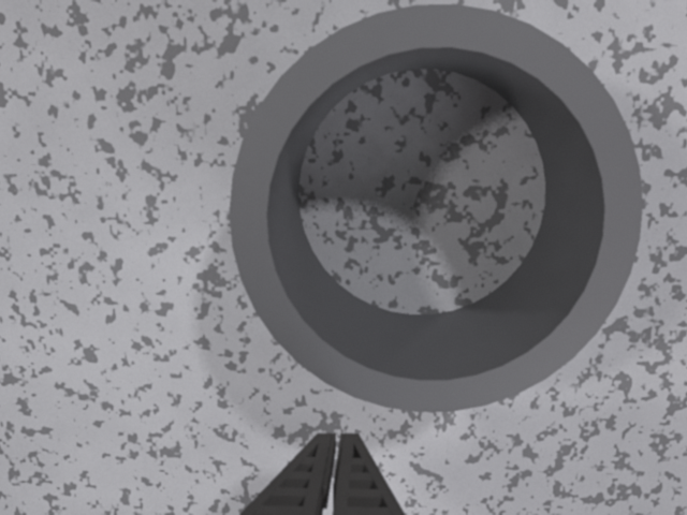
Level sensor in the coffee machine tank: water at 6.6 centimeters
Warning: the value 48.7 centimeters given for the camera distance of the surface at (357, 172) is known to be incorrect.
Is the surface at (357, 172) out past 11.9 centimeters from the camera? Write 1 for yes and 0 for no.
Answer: 1
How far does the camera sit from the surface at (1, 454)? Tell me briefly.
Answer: Its depth is about 20.3 centimeters.
